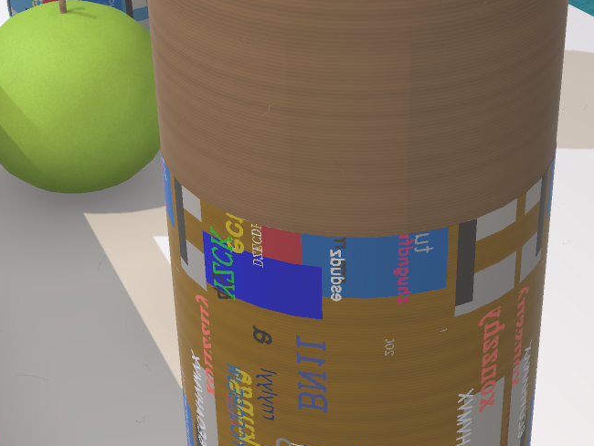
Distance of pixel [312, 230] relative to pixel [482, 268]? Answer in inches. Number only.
1.3
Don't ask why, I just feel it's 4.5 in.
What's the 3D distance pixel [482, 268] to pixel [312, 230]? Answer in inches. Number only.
1.3
